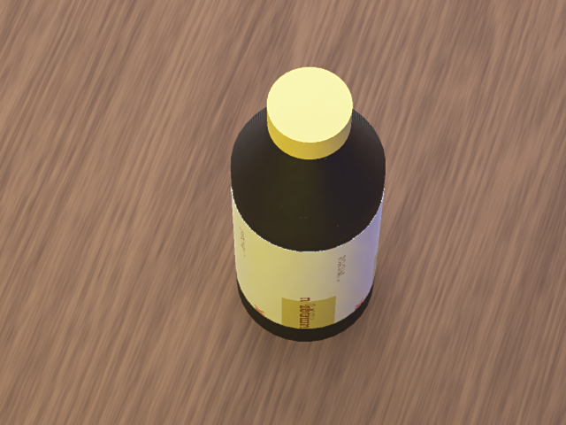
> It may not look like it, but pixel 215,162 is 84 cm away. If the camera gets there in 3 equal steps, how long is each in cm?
That would be 28 cm.
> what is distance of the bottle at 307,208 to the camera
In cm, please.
The depth is 70 cm.
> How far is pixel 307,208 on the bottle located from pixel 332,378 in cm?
I get 12 cm.
